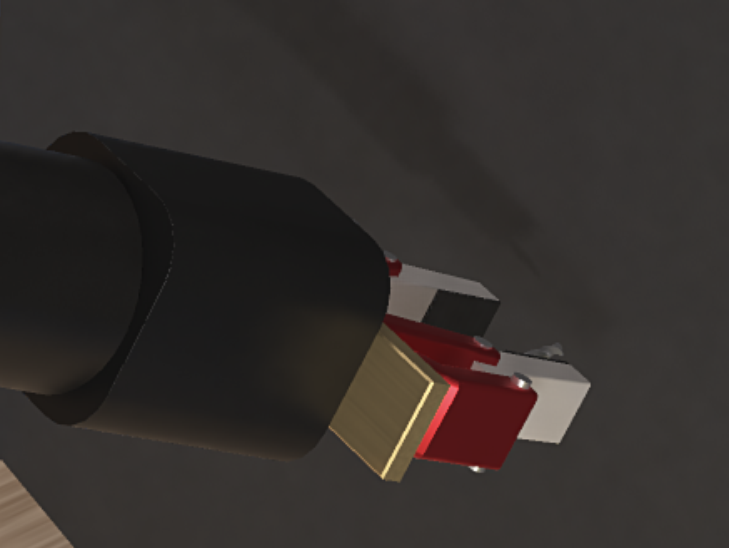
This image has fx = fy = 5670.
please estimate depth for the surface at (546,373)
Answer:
1241mm
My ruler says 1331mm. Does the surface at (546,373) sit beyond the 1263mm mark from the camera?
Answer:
yep
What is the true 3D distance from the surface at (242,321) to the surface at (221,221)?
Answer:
23mm
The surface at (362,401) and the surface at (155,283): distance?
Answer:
69mm
